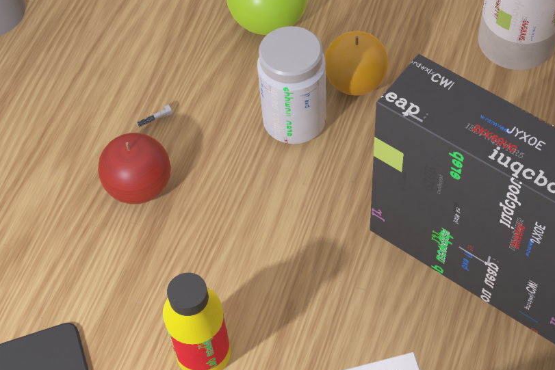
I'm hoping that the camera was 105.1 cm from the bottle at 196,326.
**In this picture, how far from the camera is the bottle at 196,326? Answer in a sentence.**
The depth of the bottle at 196,326 is 80.3 cm.

